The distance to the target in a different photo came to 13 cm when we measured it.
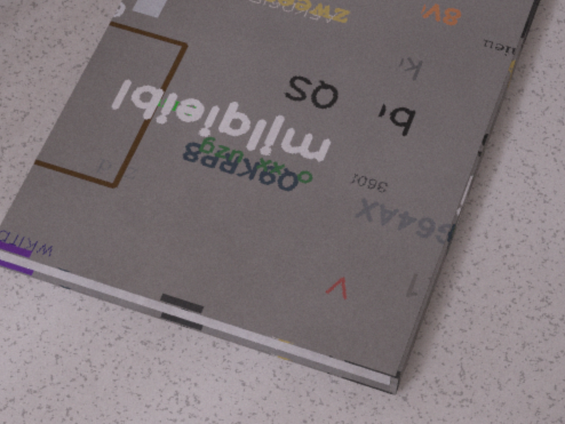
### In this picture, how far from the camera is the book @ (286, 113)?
About 57 cm from the camera.

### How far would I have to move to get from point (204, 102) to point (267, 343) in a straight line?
8 cm

